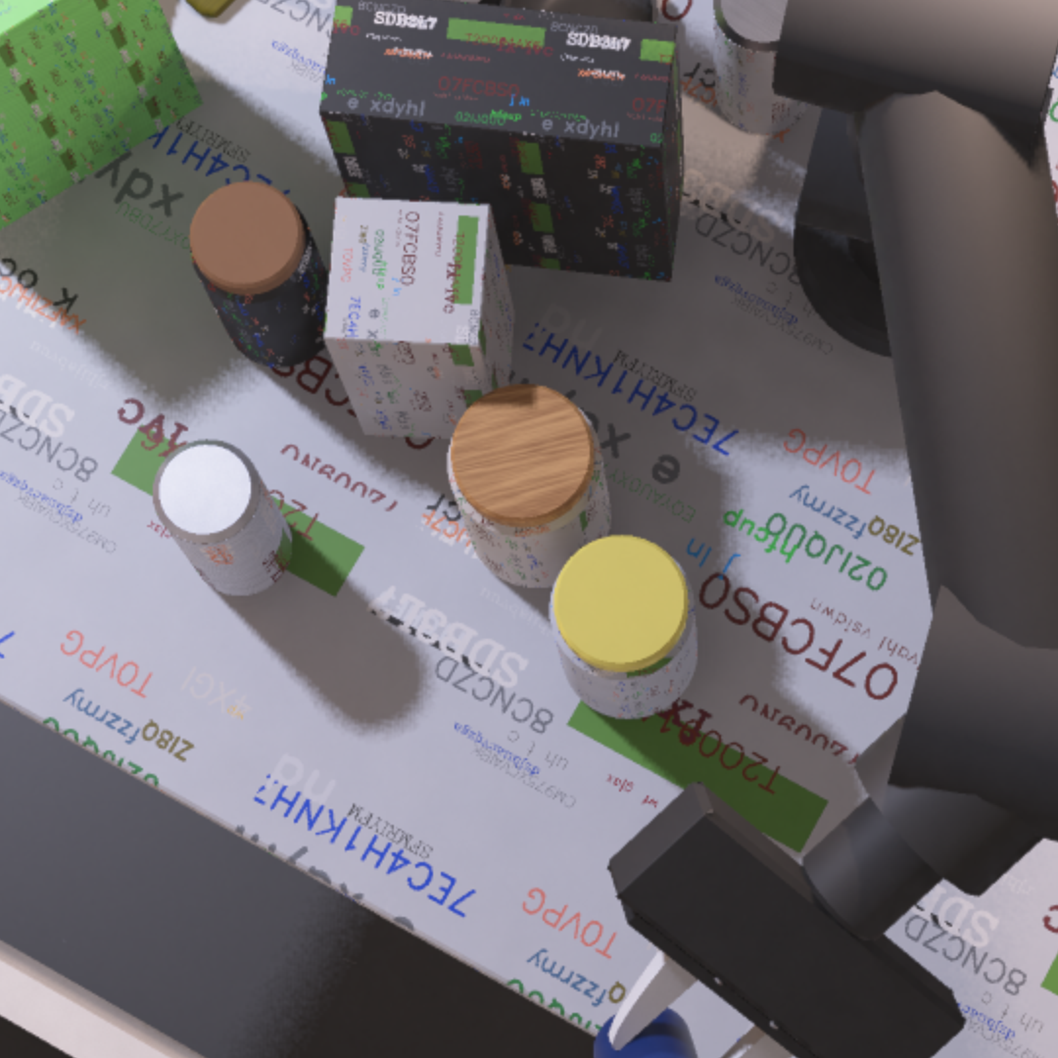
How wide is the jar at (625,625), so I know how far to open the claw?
I'd put it at 0.07 m.
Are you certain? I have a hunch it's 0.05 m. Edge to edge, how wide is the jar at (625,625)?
0.07 m, roughly.
